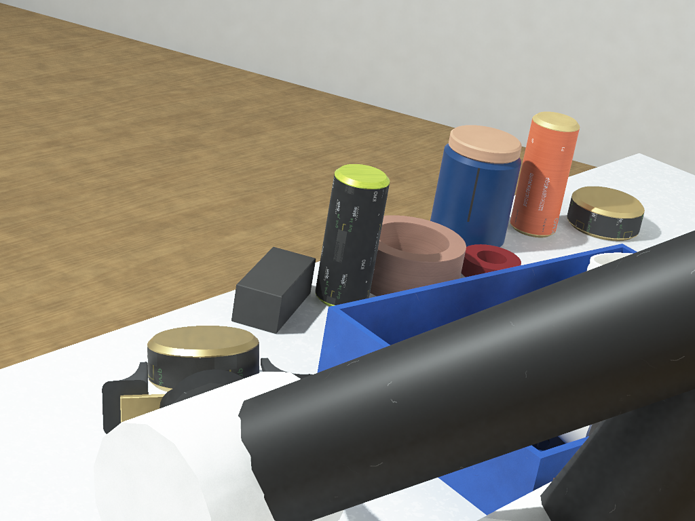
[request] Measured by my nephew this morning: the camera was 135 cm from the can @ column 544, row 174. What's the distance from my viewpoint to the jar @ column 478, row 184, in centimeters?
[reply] 129.3 centimetres
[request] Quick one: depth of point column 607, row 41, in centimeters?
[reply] 361.7 centimetres
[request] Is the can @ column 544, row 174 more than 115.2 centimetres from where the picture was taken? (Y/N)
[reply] Y
